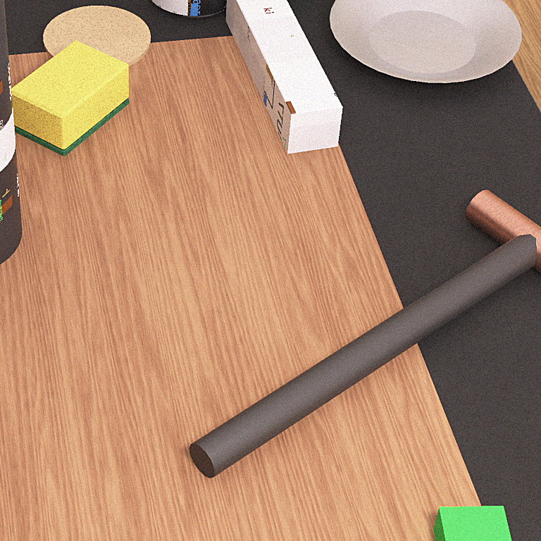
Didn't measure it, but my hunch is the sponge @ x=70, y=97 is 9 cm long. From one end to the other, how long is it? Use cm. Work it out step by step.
Depth ~ 113.3 cm
Edges: (21, 135), (115, 58)
Apparent size = sqrt((115 - 21)**2 + (135 - 58)**2) = 122 px
Focal length ~ 1430 px
Physical size = depth * apparent size / focal length = 113.3 * 122 / 1430 = 9.7 cm
